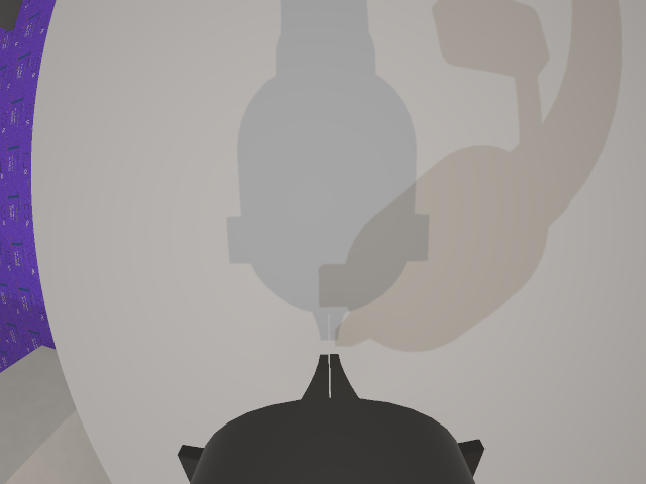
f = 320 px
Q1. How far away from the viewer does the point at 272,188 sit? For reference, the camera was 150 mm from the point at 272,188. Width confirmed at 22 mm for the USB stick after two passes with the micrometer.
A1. 150 mm

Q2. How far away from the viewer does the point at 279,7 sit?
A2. approx. 133 mm

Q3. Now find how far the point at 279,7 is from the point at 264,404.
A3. approx. 219 mm

